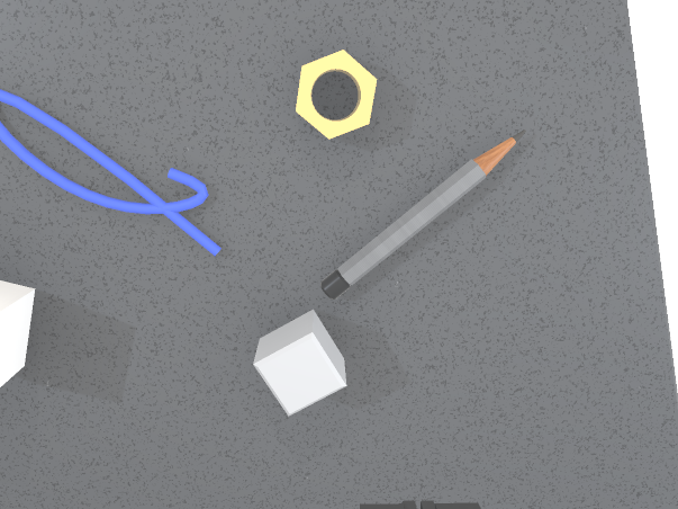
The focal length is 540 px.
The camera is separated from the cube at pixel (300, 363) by 198 millimeters.
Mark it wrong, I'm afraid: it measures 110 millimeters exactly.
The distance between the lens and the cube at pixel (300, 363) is 110 millimeters.
